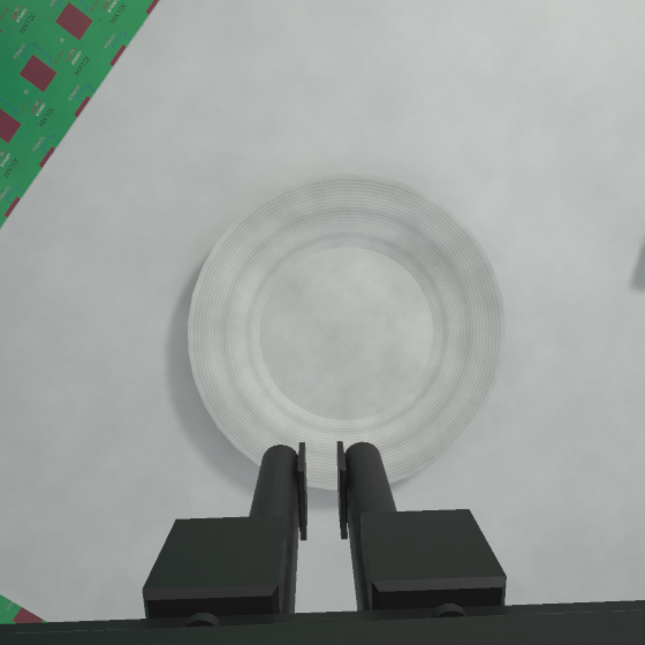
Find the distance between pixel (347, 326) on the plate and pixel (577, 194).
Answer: 19.4 cm
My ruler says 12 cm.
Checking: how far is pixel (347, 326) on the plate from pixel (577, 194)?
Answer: 12 cm
